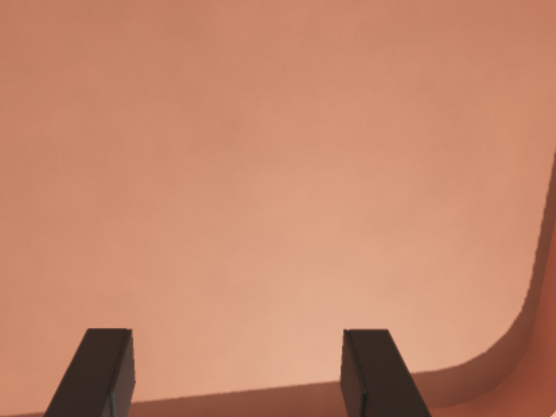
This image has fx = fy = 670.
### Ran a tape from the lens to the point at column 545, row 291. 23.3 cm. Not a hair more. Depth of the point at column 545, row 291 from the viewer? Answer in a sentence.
You said it's 23.3 cm.

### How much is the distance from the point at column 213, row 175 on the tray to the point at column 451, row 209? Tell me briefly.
Straight line: 7.8 cm.

